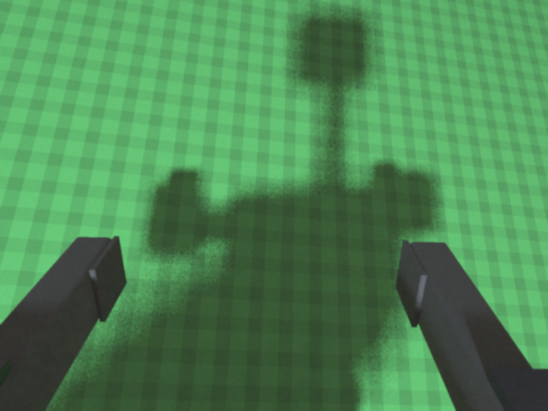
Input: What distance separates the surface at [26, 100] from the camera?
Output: 0.258 metres.
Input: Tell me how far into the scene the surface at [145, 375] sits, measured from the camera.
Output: 0.218 metres.
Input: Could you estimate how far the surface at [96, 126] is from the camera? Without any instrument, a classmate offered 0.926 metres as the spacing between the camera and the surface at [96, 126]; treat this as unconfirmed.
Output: 0.261 metres.
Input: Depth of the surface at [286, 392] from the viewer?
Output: 0.228 metres.
